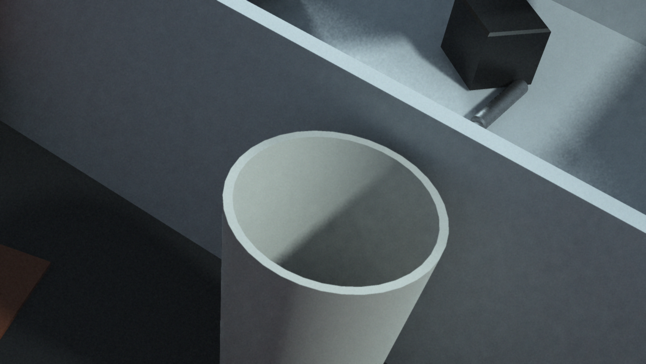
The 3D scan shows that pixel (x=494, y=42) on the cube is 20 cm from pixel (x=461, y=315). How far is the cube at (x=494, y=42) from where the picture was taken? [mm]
571 mm
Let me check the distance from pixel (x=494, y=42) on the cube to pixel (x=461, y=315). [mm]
200 mm
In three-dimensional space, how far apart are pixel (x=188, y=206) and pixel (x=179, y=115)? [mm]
46 mm
